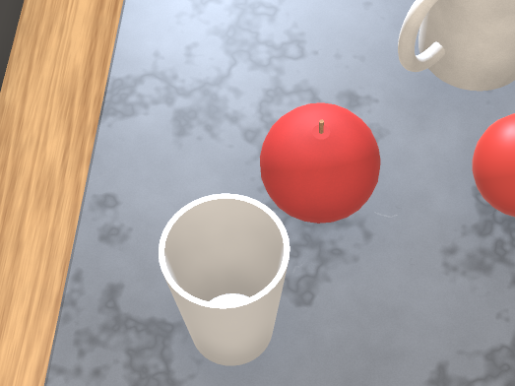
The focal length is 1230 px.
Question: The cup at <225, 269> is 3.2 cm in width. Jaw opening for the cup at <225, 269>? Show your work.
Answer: Actual size = 3.2 cm (your figure)
Answer: 3.2 cm
